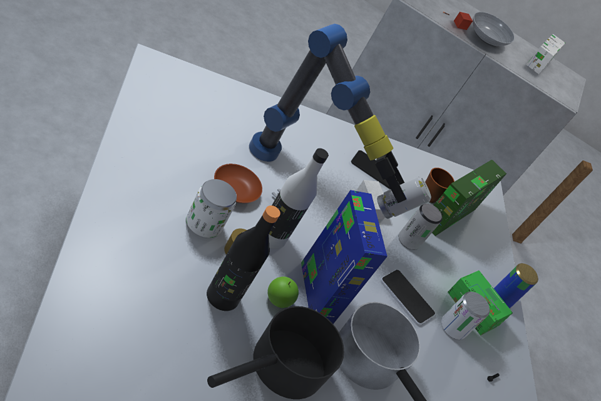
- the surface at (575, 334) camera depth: 342 centimeters
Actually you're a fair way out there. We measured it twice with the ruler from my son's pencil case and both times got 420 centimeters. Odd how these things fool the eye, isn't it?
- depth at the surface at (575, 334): 420 centimeters
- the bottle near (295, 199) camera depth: 212 centimeters
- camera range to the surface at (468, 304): 225 centimeters
